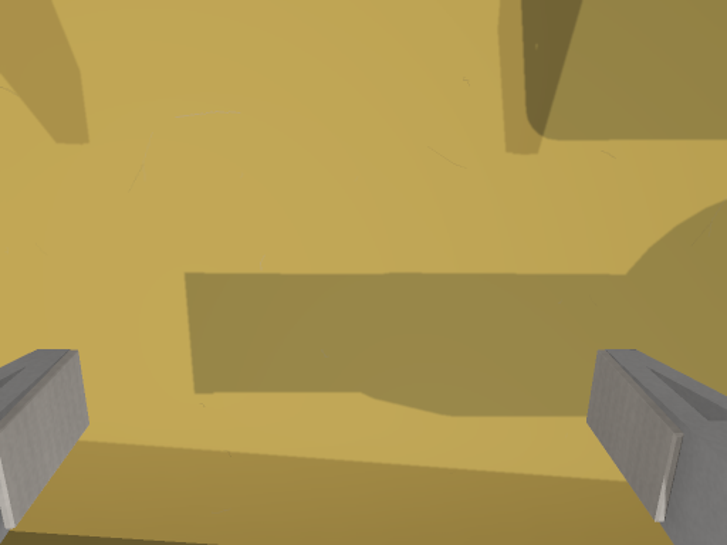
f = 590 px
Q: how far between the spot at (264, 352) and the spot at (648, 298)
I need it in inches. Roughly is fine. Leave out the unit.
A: 4
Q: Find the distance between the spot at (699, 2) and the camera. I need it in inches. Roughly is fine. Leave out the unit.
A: 5
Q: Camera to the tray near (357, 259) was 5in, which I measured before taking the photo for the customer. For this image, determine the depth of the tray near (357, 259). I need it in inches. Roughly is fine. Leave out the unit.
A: 5
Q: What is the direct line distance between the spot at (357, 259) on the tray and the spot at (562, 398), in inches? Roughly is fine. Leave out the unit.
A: 2
